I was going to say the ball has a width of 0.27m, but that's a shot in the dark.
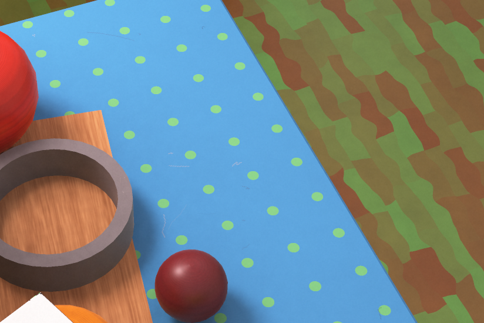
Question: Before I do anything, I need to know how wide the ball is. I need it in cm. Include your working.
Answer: Distance ≈ 65.9 cm
Edges: (154, 286), (227, 286)
Span in the image = 227 - 154 = 73 px
Focal length ≈ 1230 px
True span = distance · span in the image / focal length = 65.9 · 73 / 1230 = 3.9 cm
